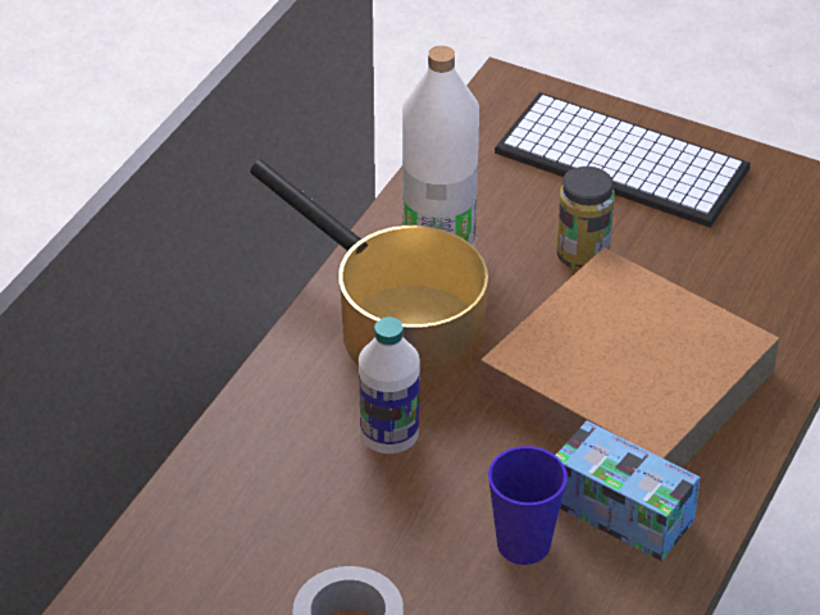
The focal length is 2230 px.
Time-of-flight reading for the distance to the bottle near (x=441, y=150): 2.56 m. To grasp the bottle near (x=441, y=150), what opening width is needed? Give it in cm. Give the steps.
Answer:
Depth ≈ 256.0 cm (as stated)
Endpoints: (402, 146), (477, 146)
Apparent span = 477 - 402 = 75 px
Real span = depth · apparent span / focal length = 256.0 · 75 / 2230 = 8.6 cm
